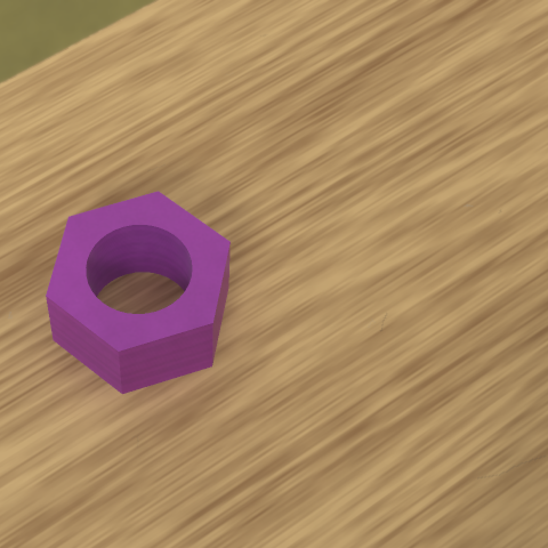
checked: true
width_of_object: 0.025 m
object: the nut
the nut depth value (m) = 0.22
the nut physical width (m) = 0.025
